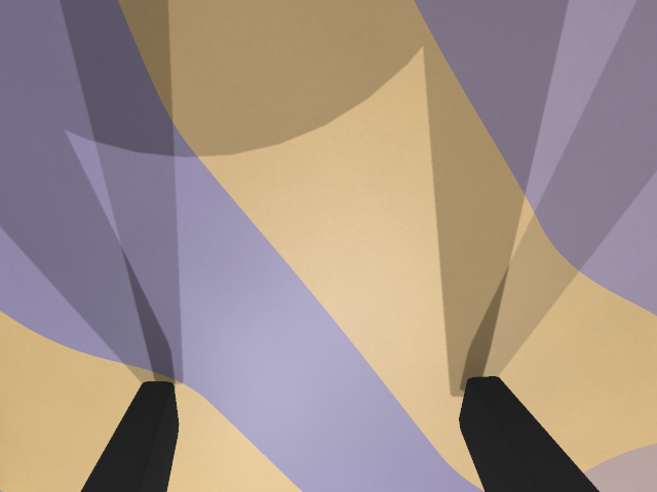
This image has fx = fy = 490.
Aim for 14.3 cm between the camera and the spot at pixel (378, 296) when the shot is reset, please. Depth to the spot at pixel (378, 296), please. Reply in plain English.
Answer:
The spot at pixel (378, 296) sits about 10.4 cm away.
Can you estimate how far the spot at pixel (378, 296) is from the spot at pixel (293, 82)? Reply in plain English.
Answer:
They're about 4.7 cm apart.
